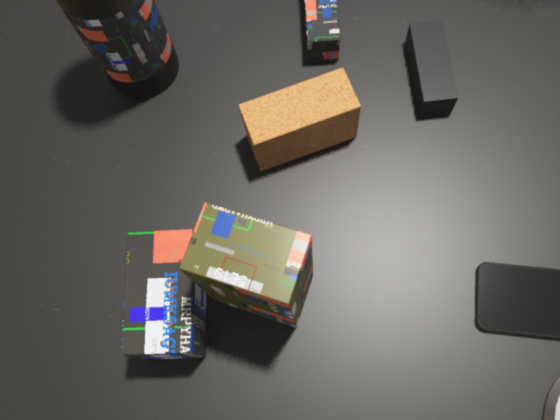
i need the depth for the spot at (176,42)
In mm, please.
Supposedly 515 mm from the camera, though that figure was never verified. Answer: 714
